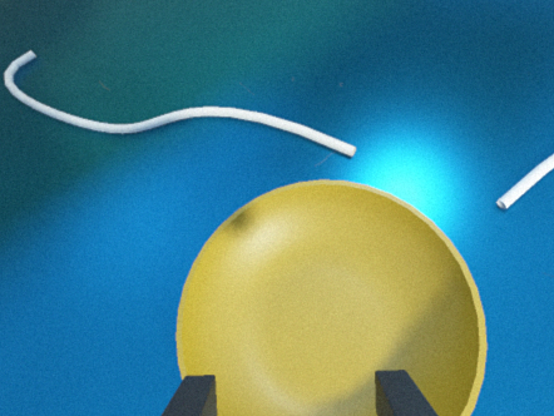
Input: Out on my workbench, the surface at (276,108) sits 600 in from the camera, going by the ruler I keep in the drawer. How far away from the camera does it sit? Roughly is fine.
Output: 600 in can't be right. It looks like about 12 in.
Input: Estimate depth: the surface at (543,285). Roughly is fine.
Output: Around 9 in.
